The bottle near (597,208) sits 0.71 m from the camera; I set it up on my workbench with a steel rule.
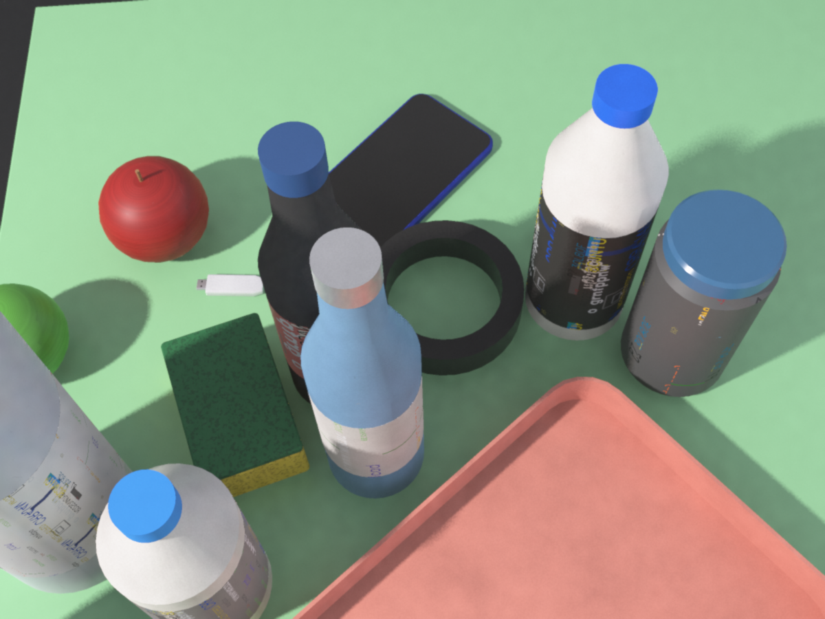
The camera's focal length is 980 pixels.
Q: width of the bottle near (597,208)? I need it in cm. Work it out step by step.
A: Depth ≈ 71.0 cm (your figure)
Edges: (542, 182), (653, 220)
Size in pixels = sqrt((653 - 542)^2 + (220 - 182)^2) = 117 px
Actual size = depth * size in pixels / focal length = 71.0 * 117 / 980 = 8.5 cm
